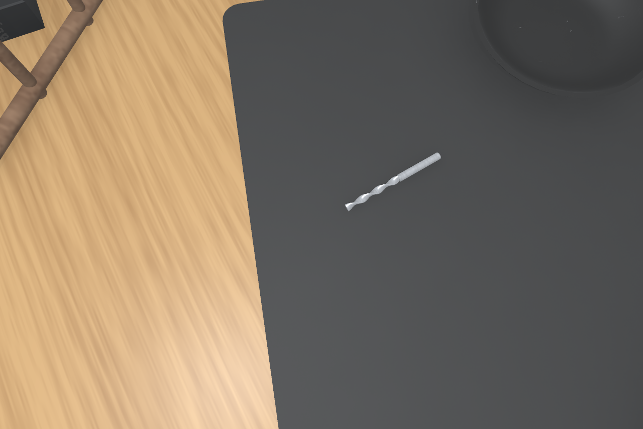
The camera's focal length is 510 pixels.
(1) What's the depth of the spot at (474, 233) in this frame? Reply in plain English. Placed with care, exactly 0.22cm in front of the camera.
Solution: It looks closer to 25cm, so I'd double-check that 0.22cm.
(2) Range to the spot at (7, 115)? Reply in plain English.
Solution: Around 26cm.
